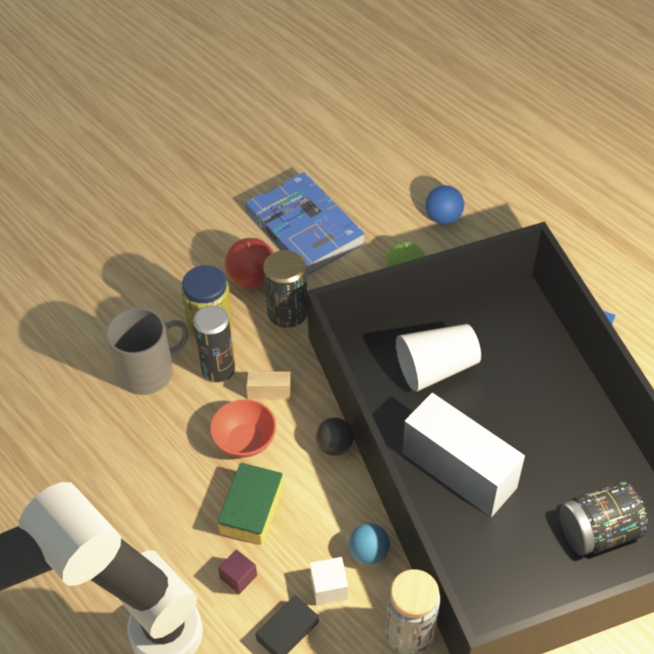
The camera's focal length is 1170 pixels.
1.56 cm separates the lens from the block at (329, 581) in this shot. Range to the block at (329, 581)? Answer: It looks closer to 1.56 metres, so I'd double-check that 1.56 cm.
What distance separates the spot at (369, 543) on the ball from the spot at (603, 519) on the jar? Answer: 0.32 metres
